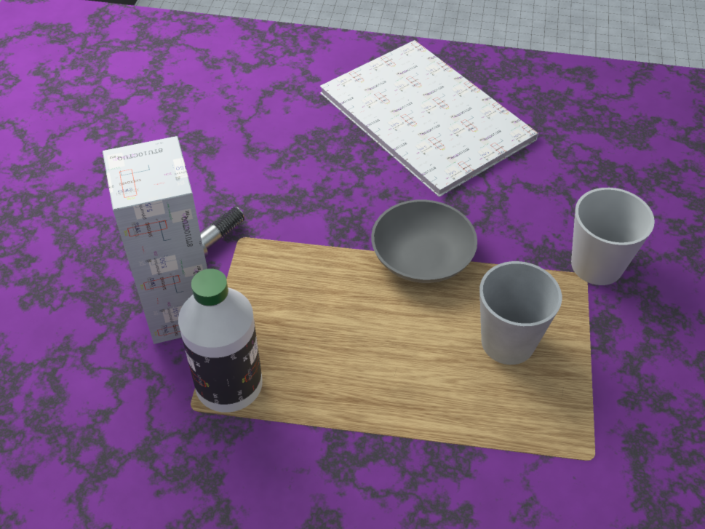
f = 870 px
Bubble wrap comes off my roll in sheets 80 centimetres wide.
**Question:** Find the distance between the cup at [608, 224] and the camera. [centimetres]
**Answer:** 94.4

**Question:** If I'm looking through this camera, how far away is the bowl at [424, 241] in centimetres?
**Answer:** 96.9

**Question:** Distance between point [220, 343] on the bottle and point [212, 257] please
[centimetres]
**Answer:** 22.8

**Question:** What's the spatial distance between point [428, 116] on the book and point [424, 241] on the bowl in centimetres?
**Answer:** 20.1

